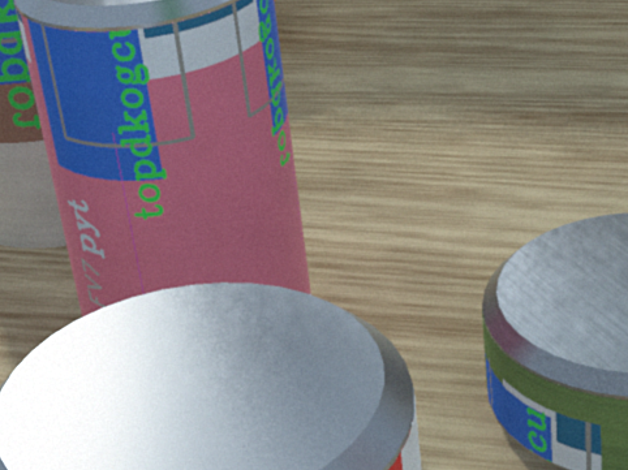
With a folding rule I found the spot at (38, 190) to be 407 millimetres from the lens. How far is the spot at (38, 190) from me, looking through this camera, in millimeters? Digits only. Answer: 407
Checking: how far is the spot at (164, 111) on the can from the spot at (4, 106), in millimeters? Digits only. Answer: 105
